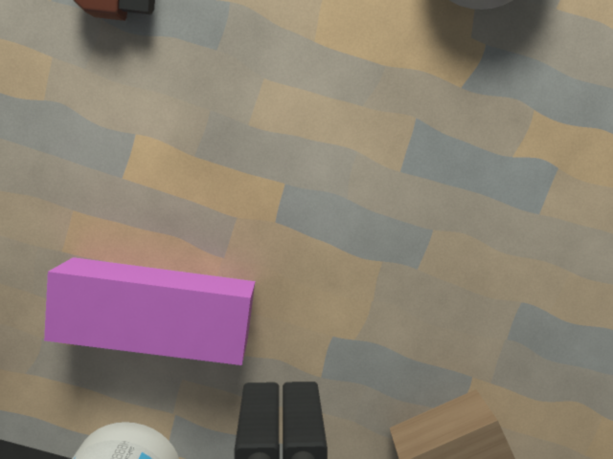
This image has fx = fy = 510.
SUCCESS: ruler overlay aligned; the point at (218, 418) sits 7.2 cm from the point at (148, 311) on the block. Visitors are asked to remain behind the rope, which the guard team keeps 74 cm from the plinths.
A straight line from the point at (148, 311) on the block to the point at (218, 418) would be 7.2 cm long.
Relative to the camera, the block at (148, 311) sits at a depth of 21.4 cm.
